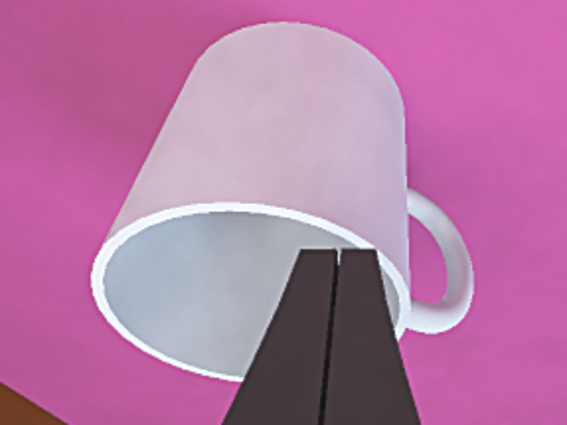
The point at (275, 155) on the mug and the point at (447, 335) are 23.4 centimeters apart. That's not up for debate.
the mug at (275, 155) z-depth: 15 centimeters
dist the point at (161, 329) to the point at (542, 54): 16.5 centimeters
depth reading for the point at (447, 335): 34 centimeters
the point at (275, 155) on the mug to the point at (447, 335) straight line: 23.4 centimeters
